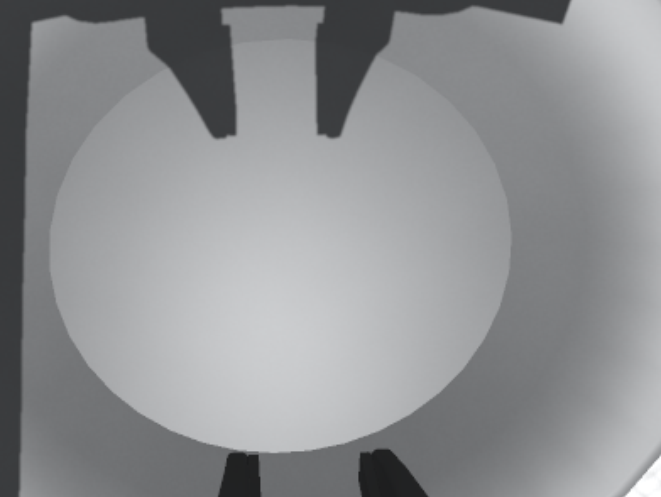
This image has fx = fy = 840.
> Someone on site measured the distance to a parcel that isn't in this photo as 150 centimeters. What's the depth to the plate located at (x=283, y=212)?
15.8 centimeters
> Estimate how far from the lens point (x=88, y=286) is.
16 centimeters
